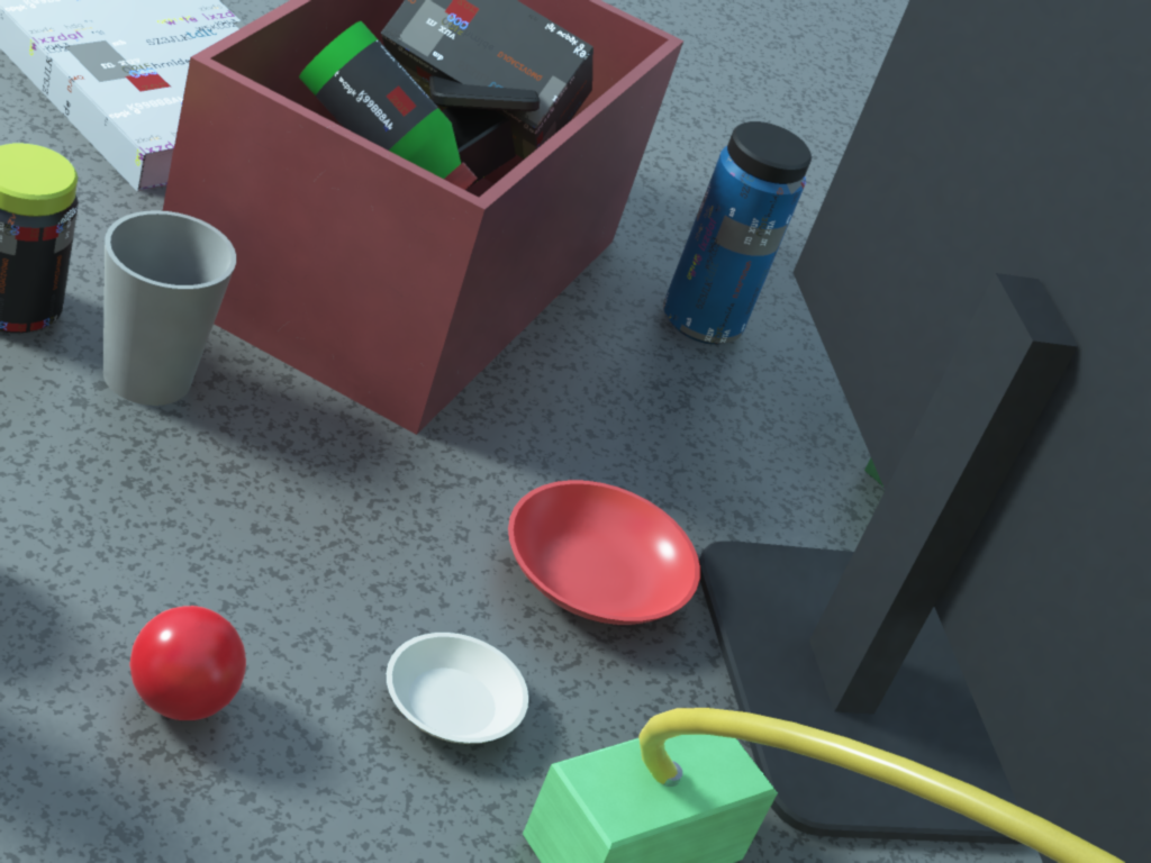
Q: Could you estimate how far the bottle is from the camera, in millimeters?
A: 1171
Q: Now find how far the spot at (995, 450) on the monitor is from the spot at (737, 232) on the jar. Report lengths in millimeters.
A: 364
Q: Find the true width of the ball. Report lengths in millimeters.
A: 55
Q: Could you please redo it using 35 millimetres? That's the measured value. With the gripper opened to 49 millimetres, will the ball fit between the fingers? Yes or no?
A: Yes
